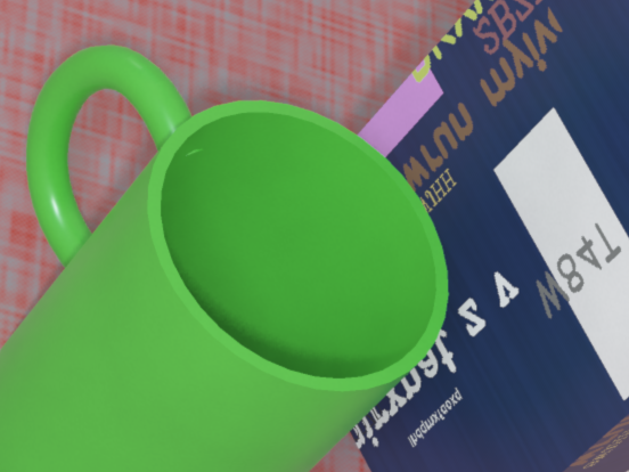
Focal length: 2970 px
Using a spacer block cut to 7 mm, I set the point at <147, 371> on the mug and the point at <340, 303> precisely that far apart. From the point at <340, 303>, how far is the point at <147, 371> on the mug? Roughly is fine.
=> Roughly 7cm. The 7 mm figure must have the wrong number or unit.
